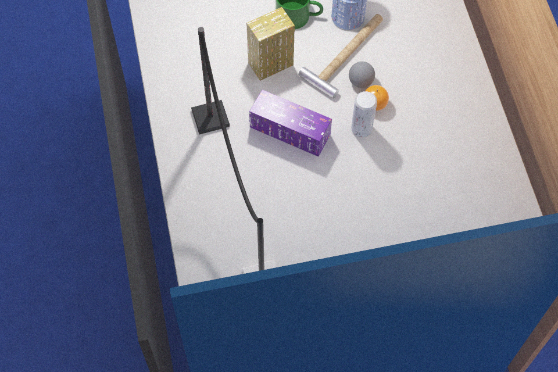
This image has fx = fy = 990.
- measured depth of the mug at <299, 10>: 254cm.
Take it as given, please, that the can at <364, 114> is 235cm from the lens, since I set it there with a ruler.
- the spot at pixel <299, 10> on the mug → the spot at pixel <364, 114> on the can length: 37cm.
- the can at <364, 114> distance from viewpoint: 235cm.
